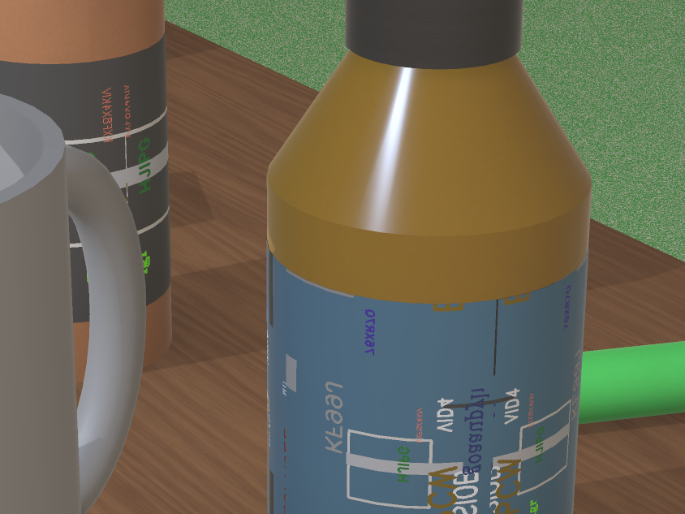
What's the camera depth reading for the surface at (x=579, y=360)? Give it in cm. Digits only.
36.8

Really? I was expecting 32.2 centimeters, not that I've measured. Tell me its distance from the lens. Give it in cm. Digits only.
36.8

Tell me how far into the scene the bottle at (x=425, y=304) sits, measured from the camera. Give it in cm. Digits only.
34.2

